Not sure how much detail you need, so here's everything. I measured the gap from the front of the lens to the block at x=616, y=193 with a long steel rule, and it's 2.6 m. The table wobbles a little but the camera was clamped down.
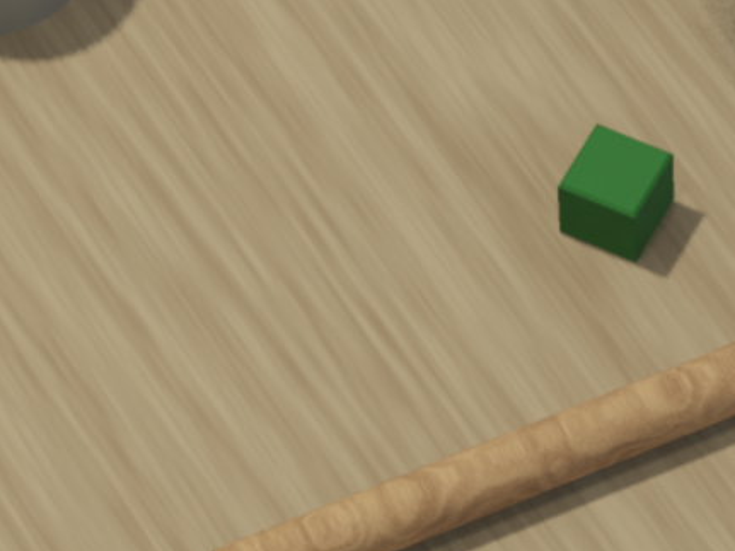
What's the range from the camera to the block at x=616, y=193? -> 2.6 m
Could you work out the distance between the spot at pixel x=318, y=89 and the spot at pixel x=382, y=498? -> about 0.23 m
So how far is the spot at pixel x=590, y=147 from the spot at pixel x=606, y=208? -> about 0.03 m
